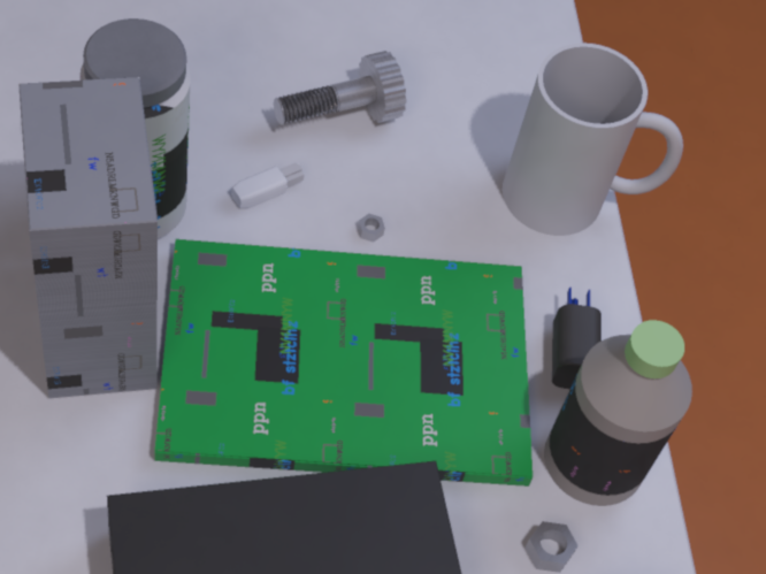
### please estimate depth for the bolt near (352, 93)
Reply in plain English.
1.037 meters from the camera.

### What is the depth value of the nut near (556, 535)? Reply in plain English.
I'd estimate 0.9 meters.

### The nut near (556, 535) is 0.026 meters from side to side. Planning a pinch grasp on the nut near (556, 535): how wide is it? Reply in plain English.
0.026 meters

